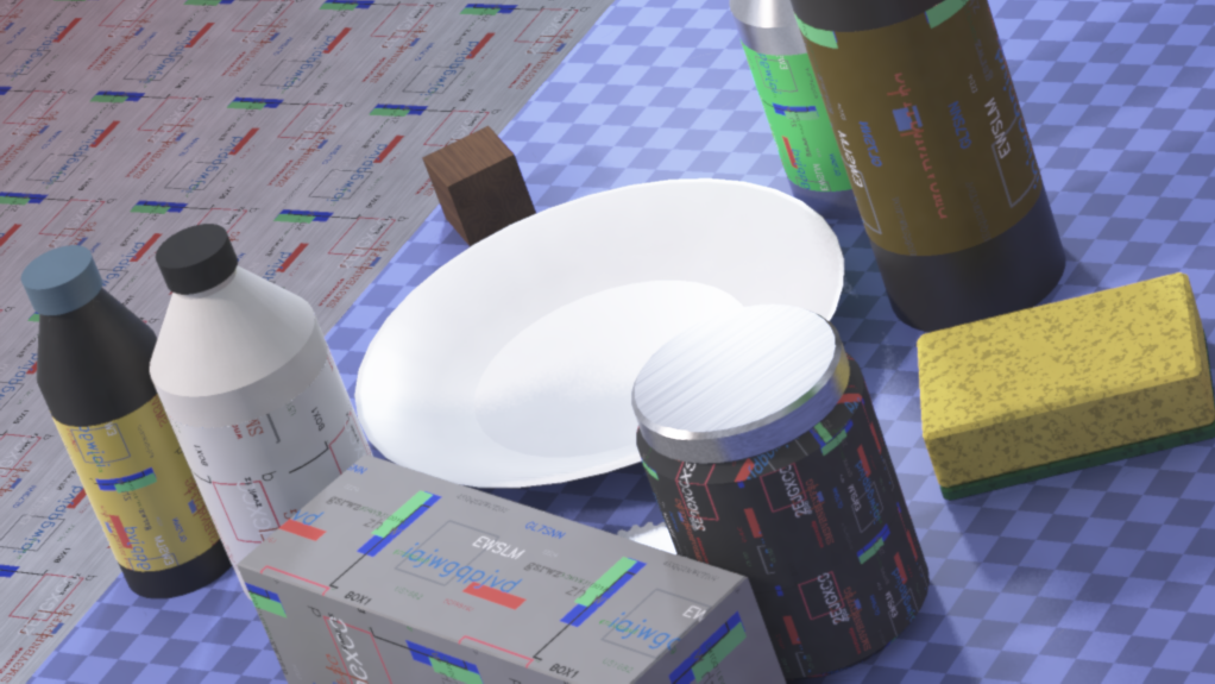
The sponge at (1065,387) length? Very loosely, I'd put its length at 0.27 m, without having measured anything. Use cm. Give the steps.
Distance ≈ 189.0 cm
Opposite edges: (921, 420), (1207, 352)
Apparent size = √((1207 - 921)² + (420 - 352)²) = 294 px
Focal length ≈ 4850 px
True size = distance · apparent size / focal length = 189.0 · 294 / 4850 = 11.5 cm
